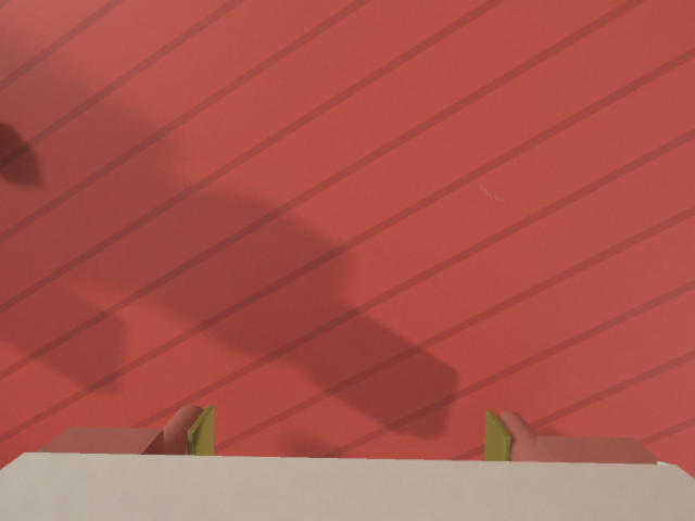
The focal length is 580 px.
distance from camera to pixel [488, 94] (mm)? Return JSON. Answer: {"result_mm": 133}
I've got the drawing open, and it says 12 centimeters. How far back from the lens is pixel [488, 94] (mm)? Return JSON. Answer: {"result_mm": 120}
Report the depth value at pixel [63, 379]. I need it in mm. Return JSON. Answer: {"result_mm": 147}
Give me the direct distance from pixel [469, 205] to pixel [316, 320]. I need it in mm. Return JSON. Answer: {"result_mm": 43}
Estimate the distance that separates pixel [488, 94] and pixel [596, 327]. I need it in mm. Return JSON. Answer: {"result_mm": 55}
